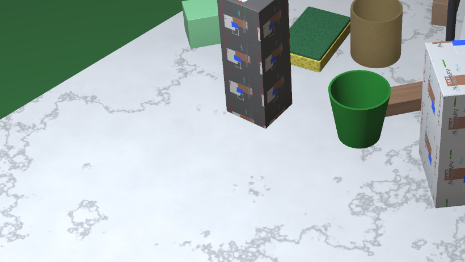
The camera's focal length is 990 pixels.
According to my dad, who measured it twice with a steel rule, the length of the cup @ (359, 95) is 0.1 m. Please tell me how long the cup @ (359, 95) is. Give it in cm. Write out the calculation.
Physical size: about 10.0 cm (given)
So the length is 10.0 cm.
